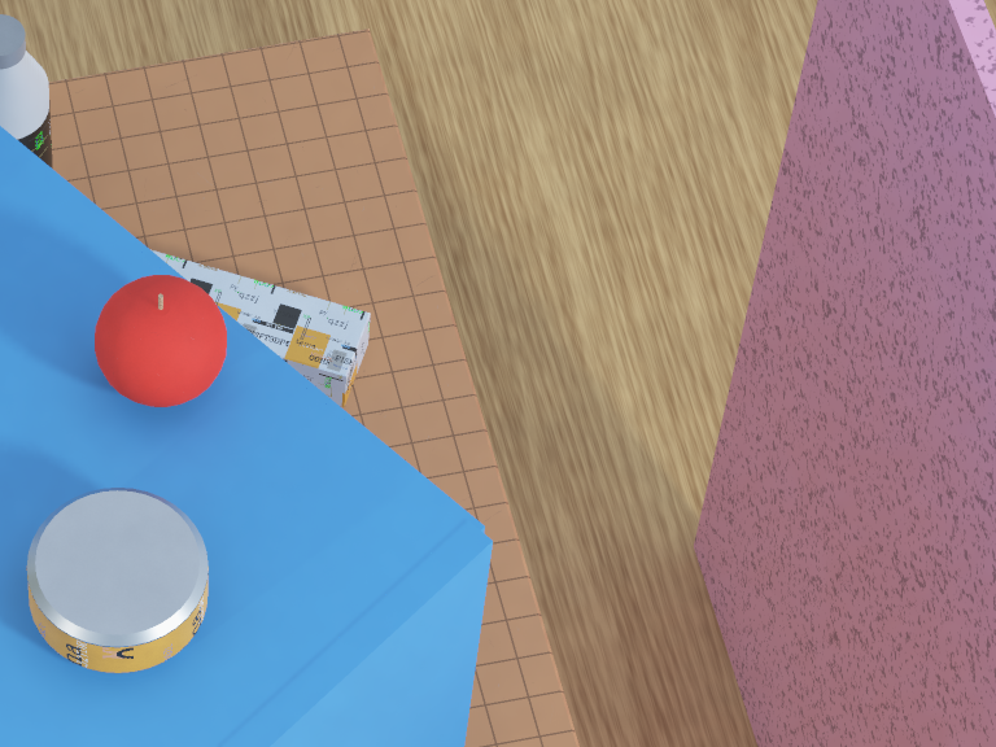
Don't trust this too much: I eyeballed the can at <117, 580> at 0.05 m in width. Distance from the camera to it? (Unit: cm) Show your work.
True span ≈ 8.4 cm
Edges: (27, 581), (208, 581)
Span in the image = 208 - 27 = 181 px
Focal length ≈ 3840 px
Depth = focal length × true span / span in the image = 3840 × 8.4 / 181 = 178.2 cm
